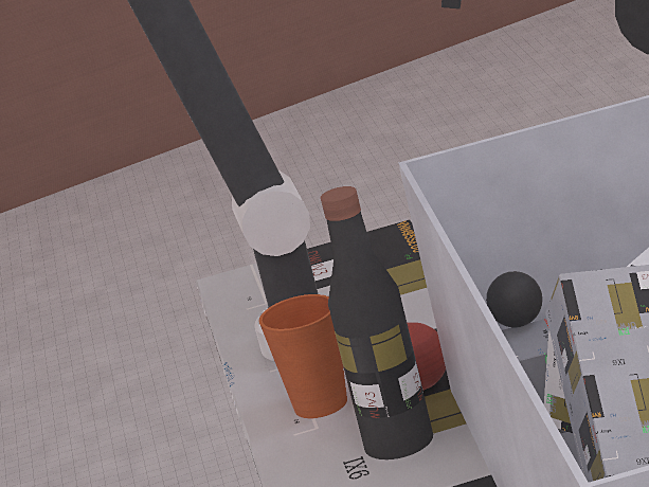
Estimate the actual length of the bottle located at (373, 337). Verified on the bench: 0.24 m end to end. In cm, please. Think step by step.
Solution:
True size = 24.0 cm (your figure)
There's nothing to calculate: the length is 24.0 cm.
